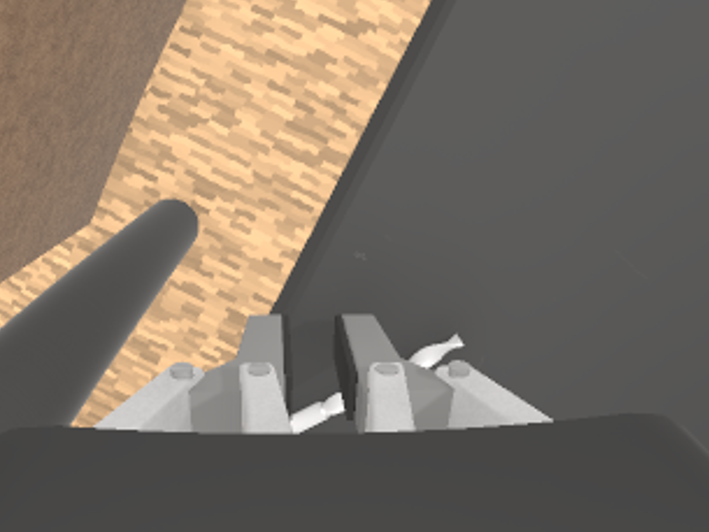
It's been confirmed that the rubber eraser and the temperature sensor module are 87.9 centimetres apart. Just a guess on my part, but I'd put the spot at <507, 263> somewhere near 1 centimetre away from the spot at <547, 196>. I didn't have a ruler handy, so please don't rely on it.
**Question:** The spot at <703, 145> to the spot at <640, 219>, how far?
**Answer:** 3.1 centimetres

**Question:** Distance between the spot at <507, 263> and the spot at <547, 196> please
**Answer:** 2.1 centimetres

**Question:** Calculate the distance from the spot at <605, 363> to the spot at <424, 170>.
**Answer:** 8.3 centimetres

